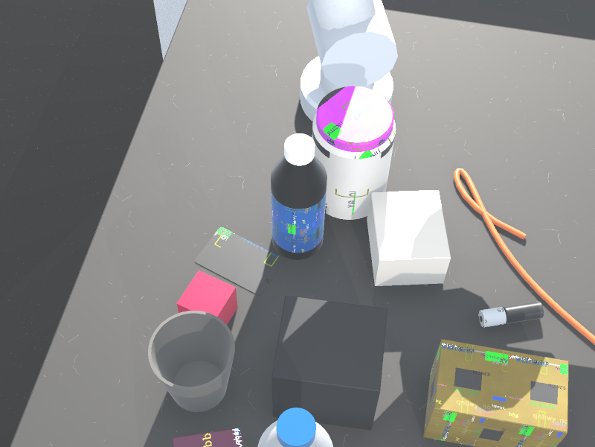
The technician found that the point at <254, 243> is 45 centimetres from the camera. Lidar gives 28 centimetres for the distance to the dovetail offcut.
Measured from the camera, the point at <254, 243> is 45 centimetres away.
